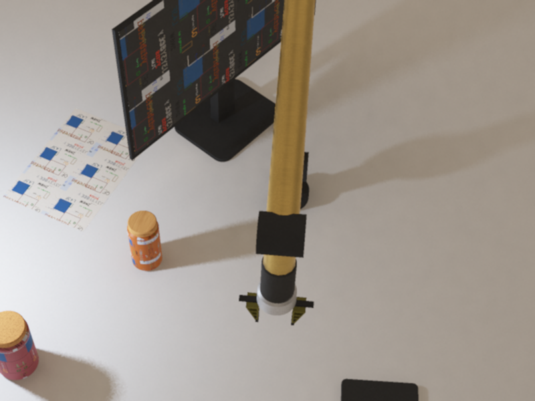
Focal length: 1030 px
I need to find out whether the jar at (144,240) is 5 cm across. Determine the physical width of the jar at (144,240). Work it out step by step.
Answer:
Depth ≈ 209.8 cm
Edge pixels: (129, 242), (159, 238)
Span in pixels = sqrt((159 - 129)^2 + (242 - 238)^2) = 30 px
Actual span = depth * span in pixels / focal length = 209.8 * 30 / 1030 = 6.1 cm
